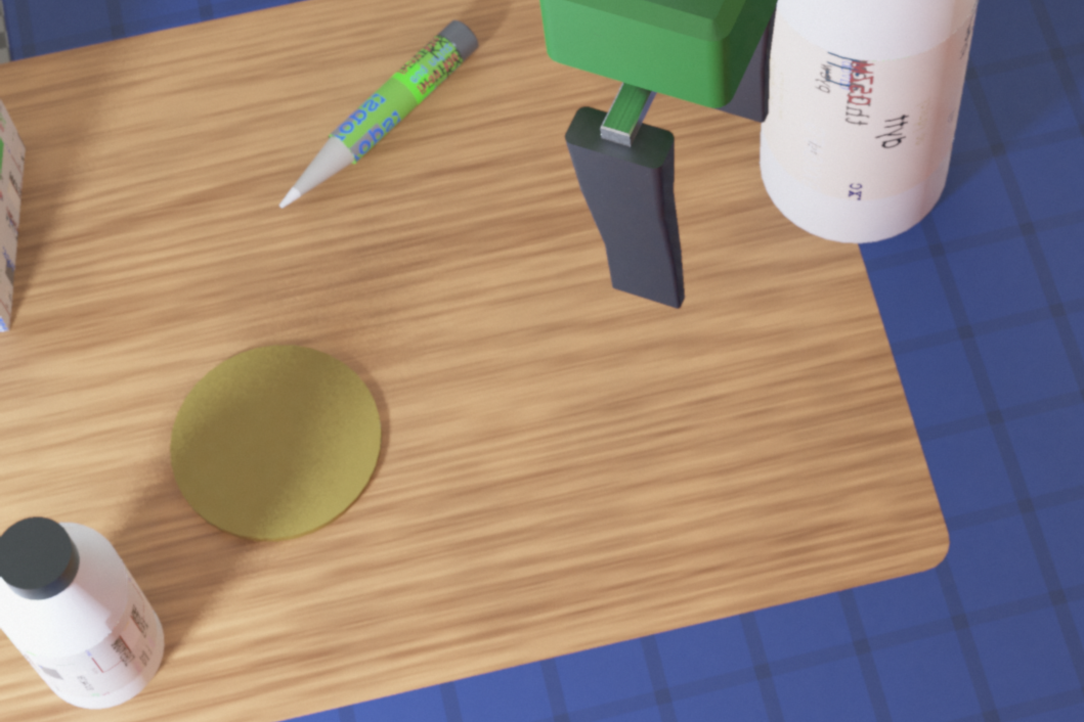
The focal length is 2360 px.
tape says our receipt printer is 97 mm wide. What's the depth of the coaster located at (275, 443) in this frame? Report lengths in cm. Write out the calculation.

Physical size ≈ 9.3 cm
Opposite edges: (180, 490), (371, 395)
Size in the image = √((371 − 180)² + (490 − 395)²) = 213 px
Distance from the camera = focal length × physical size / size in the image = 2360 × 9.3 / 213 = 103.0 cm
